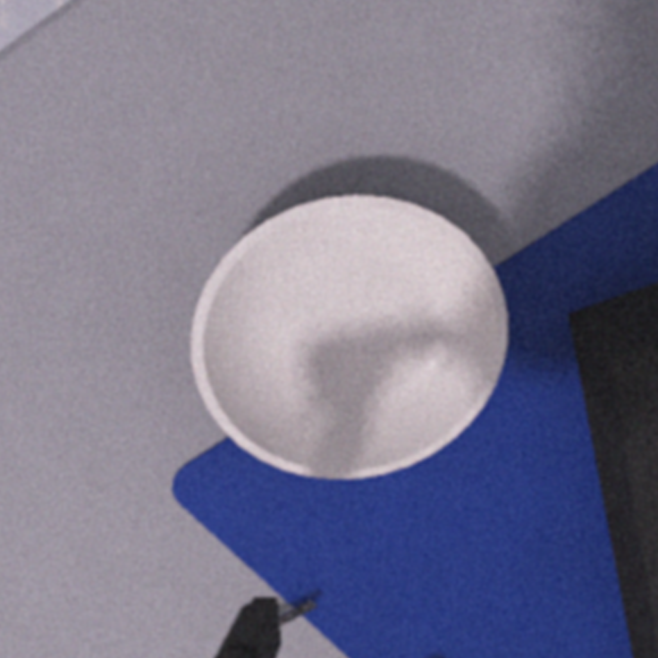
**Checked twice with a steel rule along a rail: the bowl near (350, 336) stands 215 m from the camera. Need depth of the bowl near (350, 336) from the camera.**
That 215 m doesn't fit this picture. I'd estimate 215 mm.

